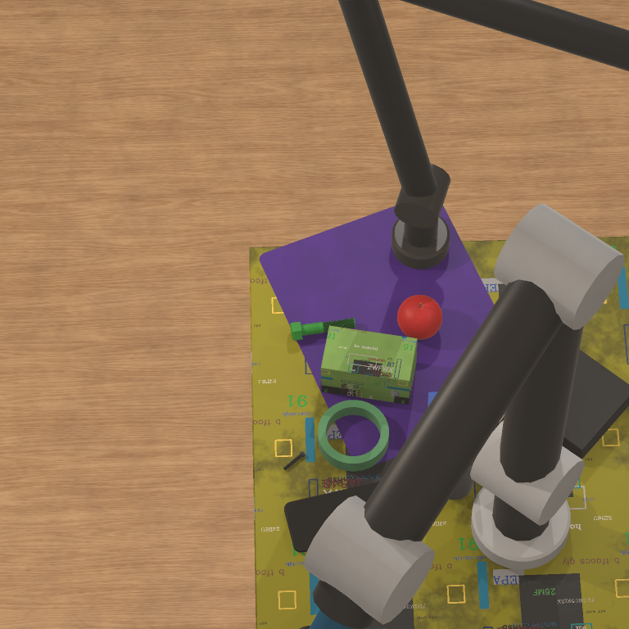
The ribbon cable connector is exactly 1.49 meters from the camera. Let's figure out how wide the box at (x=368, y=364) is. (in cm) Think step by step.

Distance ≈ 365.1 cm
Opposite edges: (323, 358), (414, 371)
Size in the image = √((414 - 323)² + (371 - 358)²) = 92 px
Focal length ≈ 2650 px
Physical size = distance · size in the image / focal length = 365.1 · 92 / 2650 = 12.7 cm
